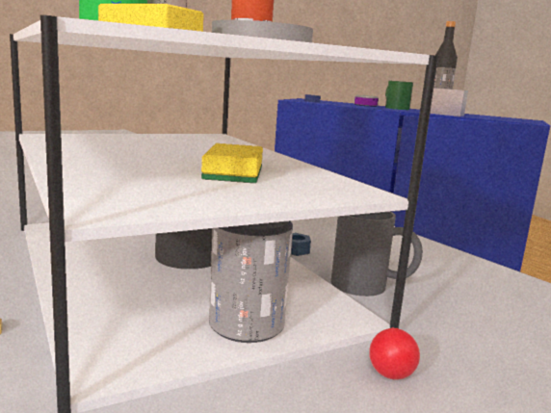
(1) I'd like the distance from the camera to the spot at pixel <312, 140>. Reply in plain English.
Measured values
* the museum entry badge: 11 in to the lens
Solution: Maybe 70 in.
